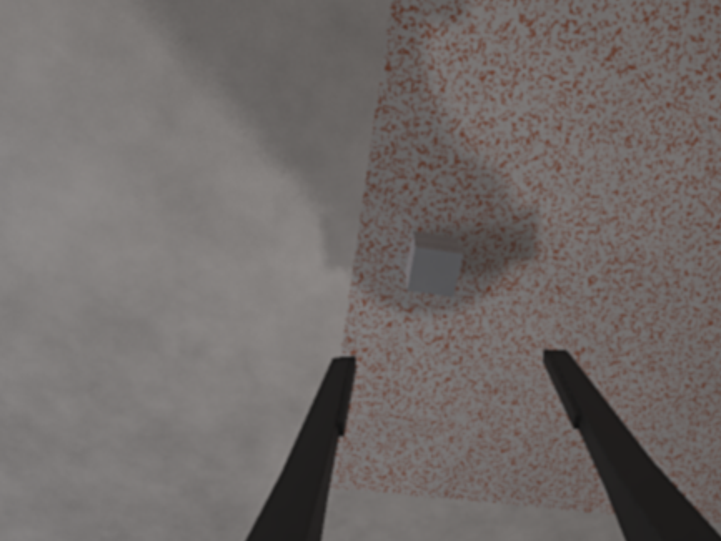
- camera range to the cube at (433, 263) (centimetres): 21.7
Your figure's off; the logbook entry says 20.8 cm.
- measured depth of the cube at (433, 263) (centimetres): 20.8
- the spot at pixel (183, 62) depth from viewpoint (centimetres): 20.4
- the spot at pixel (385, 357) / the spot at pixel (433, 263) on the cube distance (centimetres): 8
